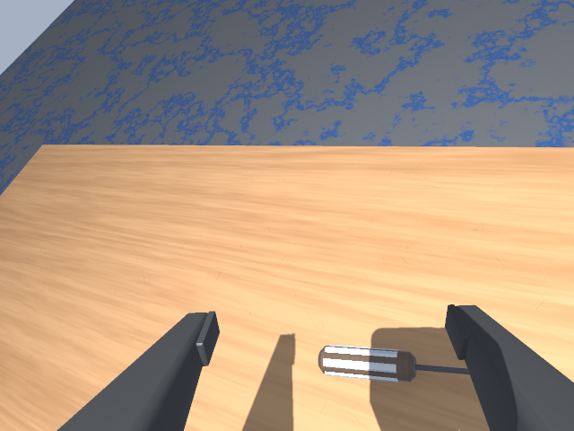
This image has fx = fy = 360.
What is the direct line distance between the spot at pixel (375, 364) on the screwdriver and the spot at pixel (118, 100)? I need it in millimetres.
A string stretched from the spot at pixel (375, 364) on the screwdriver to the spot at pixel (118, 100) would measure 2428 mm.

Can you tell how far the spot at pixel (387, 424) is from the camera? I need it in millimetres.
The distance between the lens and the spot at pixel (387, 424) is 217 mm.

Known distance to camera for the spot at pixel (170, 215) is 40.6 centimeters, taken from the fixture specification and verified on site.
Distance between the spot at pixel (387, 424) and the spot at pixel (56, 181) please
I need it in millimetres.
Straight-line distance, the spot at pixel (387, 424) to the spot at pixel (56, 181): 542 mm.

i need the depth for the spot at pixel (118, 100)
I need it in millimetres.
Along the camera's viewing axis, the spot at pixel (118, 100) is 2238 mm out.

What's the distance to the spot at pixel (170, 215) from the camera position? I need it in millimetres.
The distance from the camera to the spot at pixel (170, 215) is 406 mm.

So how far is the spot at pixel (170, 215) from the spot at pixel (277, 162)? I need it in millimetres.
A string stretched from the spot at pixel (170, 215) to the spot at pixel (277, 162) would measure 129 mm.

